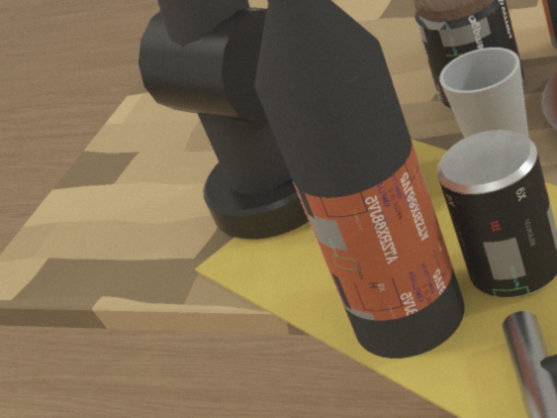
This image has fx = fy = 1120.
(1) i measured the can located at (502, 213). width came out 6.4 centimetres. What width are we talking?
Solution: 6.4 centimetres
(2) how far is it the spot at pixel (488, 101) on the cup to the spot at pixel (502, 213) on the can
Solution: approx. 13.2 centimetres
